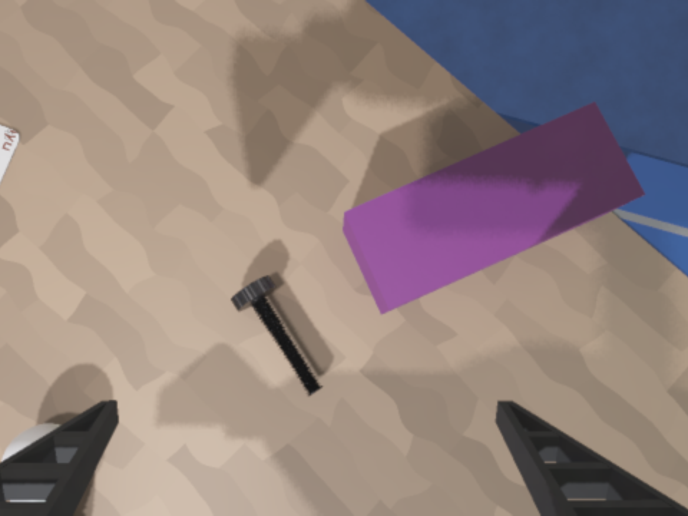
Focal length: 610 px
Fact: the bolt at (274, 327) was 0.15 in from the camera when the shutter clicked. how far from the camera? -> 0.15 in can't be right. It looks like about 7.4 in.
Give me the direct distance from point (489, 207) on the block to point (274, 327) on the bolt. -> 2.9 in
